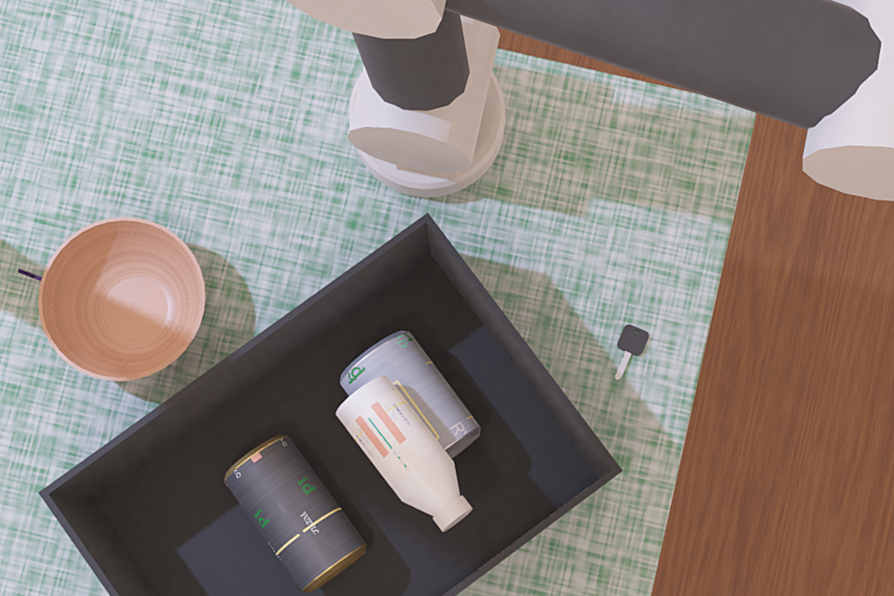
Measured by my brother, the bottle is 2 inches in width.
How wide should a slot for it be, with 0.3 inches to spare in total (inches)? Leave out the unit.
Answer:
2.3
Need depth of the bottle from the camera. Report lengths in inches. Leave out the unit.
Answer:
41.6
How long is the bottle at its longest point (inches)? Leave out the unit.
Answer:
5.1
